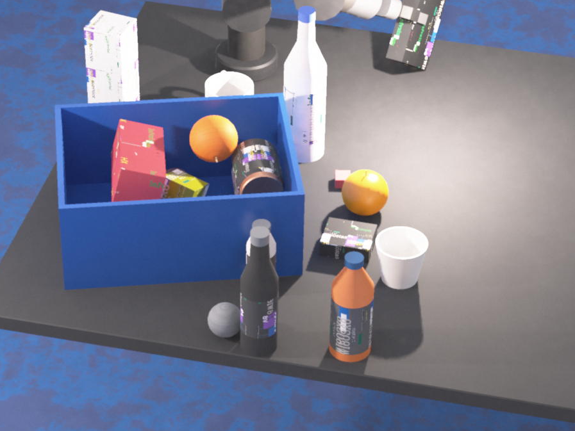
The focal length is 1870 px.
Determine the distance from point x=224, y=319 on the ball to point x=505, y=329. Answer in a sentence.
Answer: As the crow flies, point x=224, y=319 on the ball to point x=505, y=329 is 1.5 ft.
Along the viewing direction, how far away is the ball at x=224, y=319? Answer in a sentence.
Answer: In camera coordinates, the ball at x=224, y=319 has a depth of 9.8 ft.
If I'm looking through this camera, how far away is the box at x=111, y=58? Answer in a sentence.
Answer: The box at x=111, y=58 has a depth from the camera of 11.2 ft.
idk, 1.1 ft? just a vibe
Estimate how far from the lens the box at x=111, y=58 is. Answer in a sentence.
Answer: The distance between the lens and the box at x=111, y=58 is 11.2 ft.
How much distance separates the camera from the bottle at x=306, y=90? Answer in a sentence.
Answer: The camera sees the bottle at x=306, y=90 at a depth of 10.9 ft.
